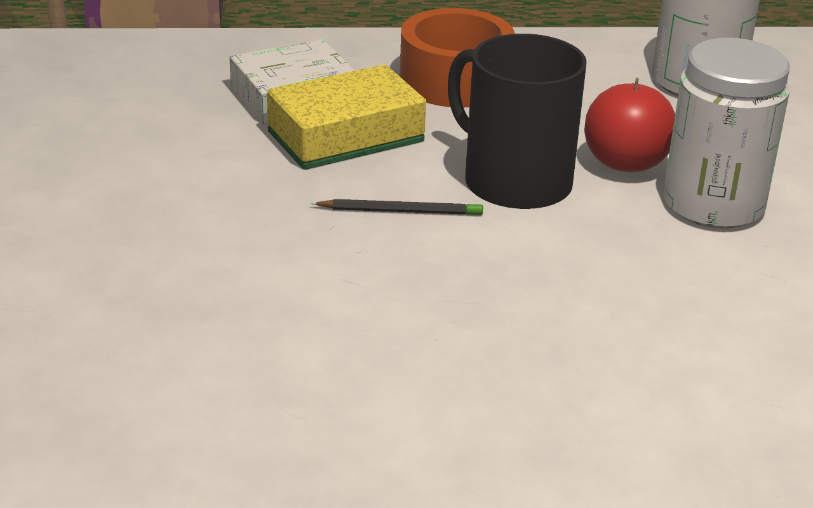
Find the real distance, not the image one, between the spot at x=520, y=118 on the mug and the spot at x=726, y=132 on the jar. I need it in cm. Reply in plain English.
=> They're about 14.9 cm apart.
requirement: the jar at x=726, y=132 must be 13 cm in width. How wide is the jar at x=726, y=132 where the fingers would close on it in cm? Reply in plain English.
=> It measures about 7.7 cm.
